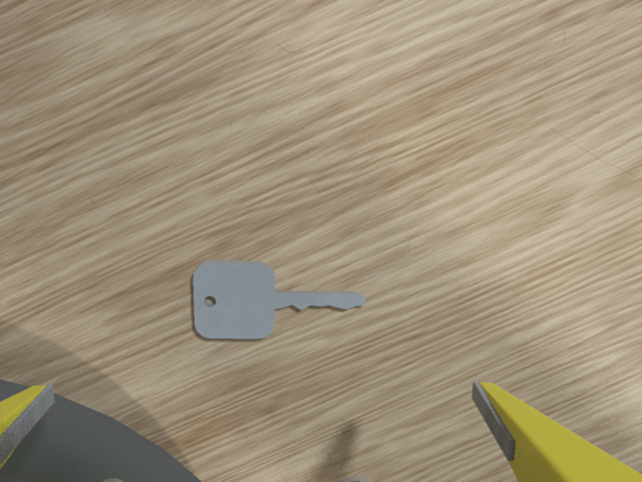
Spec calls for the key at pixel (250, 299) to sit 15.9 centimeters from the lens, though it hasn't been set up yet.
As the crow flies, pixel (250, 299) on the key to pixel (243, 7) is 9.2 centimeters.
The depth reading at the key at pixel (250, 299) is 18.6 centimeters.
